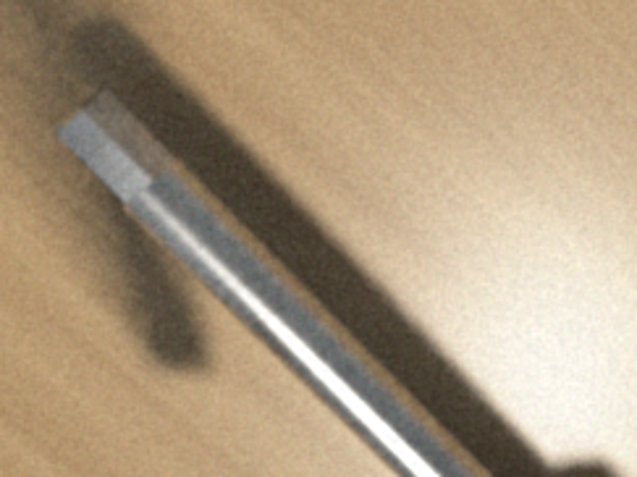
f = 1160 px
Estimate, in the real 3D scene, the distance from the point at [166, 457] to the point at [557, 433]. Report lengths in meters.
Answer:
0.047 m
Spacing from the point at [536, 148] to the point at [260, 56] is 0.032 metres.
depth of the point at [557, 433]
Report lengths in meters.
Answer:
0.142 m
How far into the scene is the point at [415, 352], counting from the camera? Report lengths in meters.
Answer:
0.14 m
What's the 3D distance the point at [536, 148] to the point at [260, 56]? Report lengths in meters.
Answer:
0.032 m
